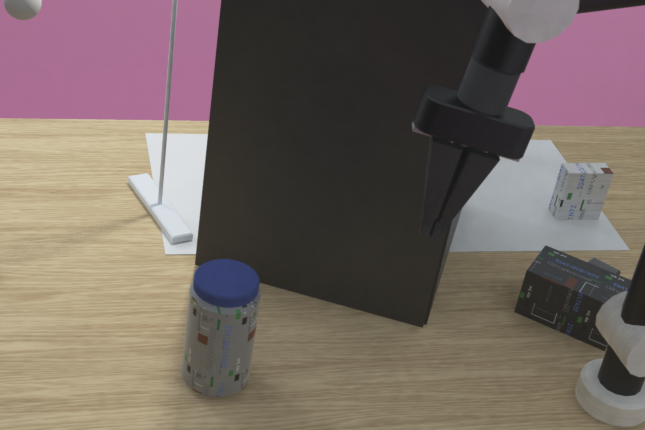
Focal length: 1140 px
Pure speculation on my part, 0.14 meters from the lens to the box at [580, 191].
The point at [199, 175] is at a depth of 1.67 meters.
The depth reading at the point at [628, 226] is 1.73 meters.
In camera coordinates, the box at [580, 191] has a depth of 1.69 meters.
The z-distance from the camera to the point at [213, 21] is 4.34 meters.
